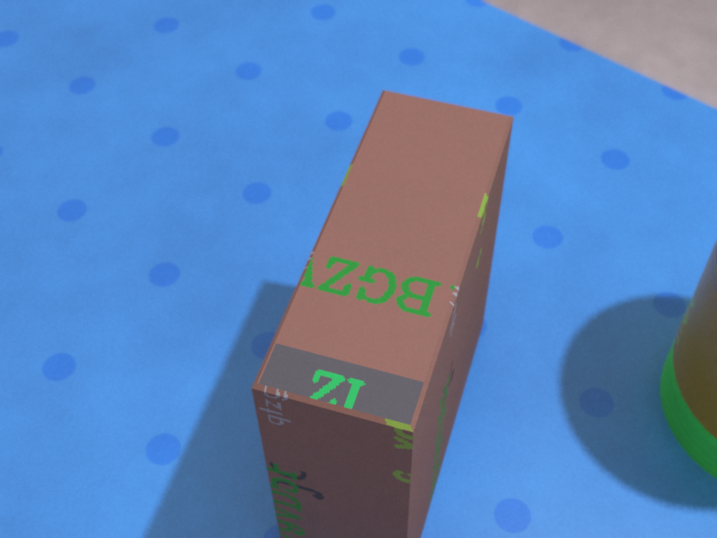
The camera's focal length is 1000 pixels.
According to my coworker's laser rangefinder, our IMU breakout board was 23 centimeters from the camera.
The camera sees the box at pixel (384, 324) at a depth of 18 centimeters.
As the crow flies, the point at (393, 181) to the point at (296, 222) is 10 centimeters.
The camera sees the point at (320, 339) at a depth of 18 centimeters.
